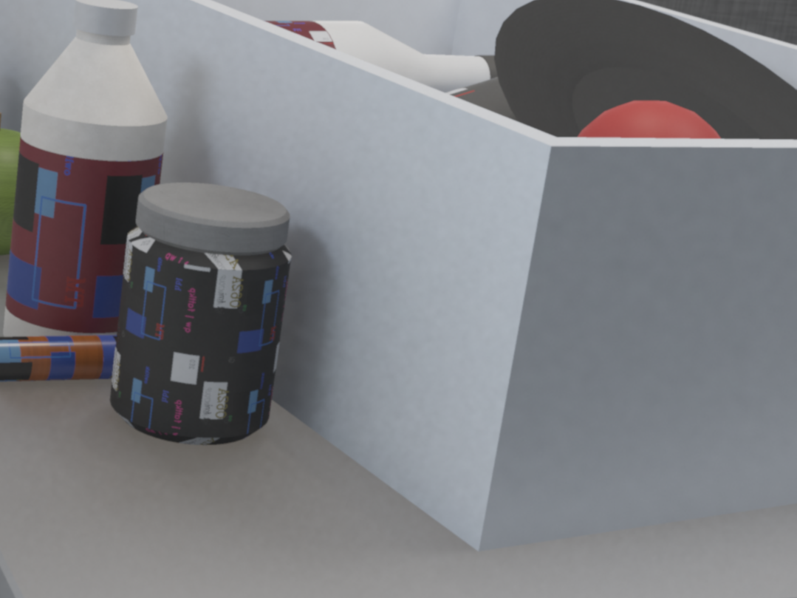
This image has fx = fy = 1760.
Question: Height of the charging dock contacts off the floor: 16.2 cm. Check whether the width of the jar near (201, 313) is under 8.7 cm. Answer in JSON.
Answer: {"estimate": true}

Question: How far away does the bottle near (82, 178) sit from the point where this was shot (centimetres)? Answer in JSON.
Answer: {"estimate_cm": 83.7}

